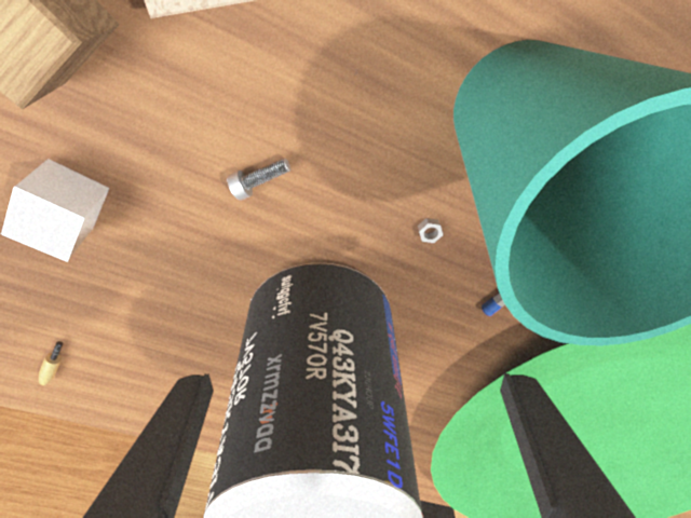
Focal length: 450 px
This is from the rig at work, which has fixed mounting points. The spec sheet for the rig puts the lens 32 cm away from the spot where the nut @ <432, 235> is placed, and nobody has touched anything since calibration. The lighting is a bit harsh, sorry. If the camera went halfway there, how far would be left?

Going by the figure you gave, it's 16 cm.

